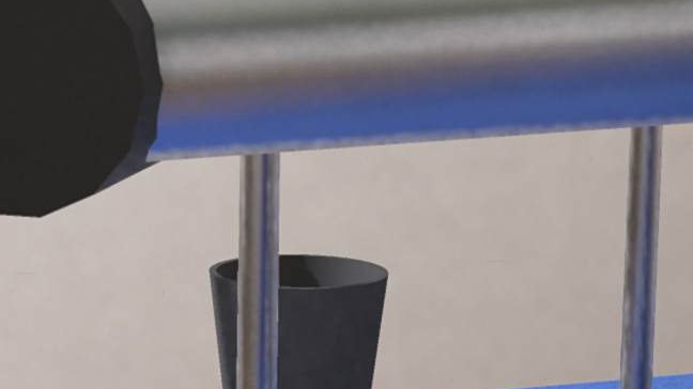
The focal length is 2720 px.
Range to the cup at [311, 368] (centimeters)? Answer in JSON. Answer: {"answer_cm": 114.2}
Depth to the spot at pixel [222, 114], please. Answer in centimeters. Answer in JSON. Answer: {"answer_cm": 58.9}
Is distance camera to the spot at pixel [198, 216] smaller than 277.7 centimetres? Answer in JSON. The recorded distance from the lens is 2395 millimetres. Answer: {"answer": true}
